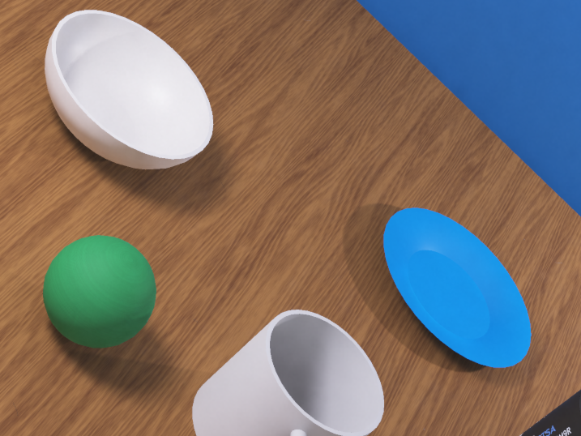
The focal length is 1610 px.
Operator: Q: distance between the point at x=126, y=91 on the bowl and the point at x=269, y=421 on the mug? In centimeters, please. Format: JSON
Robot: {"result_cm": 30.4}
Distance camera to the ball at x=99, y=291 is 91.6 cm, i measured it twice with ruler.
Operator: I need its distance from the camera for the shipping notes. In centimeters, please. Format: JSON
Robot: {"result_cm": 91.6}
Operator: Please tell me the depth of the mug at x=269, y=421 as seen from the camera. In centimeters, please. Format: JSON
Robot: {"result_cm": 93.8}
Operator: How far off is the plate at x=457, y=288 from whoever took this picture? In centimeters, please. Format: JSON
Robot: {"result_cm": 125.1}
